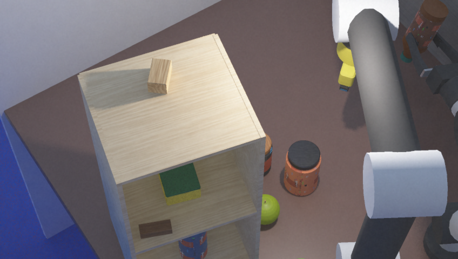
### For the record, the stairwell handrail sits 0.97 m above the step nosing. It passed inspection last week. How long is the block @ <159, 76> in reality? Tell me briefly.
Roughly 0.06 m.

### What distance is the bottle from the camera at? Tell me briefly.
Roughly 2.07 m.

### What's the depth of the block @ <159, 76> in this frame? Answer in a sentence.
Its depth is about 1.55 m.

